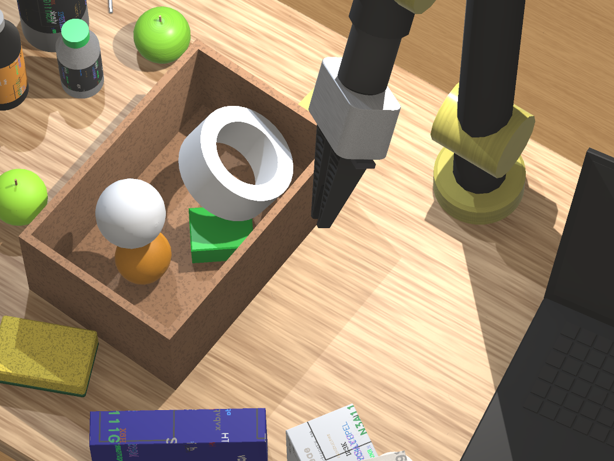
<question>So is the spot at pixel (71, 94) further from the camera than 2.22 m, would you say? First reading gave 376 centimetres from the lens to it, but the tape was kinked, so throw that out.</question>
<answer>yes</answer>
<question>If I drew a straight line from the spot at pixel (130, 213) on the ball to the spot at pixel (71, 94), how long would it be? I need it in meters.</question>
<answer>0.27</answer>
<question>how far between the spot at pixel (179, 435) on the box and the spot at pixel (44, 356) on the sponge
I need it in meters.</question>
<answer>0.2</answer>
